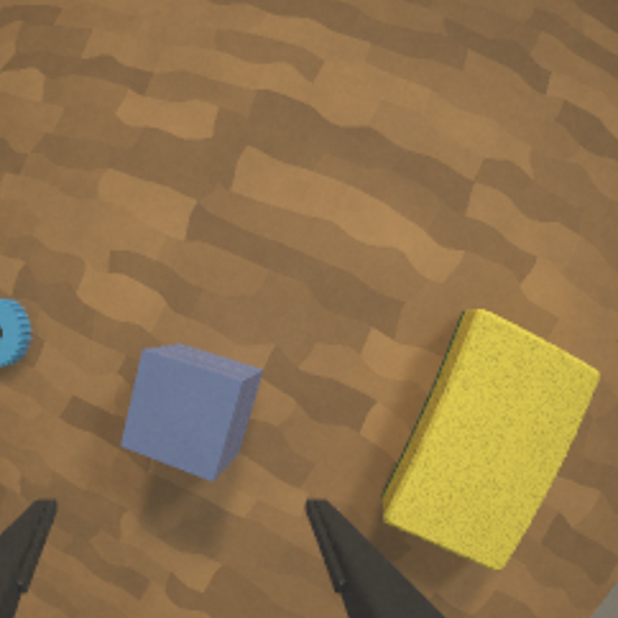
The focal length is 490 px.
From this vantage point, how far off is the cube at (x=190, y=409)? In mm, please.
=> Looks like 215 mm.
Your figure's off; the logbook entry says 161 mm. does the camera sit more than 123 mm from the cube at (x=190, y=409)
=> Yes
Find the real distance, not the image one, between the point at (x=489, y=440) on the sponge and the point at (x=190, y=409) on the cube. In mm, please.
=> It comes to 105 mm.
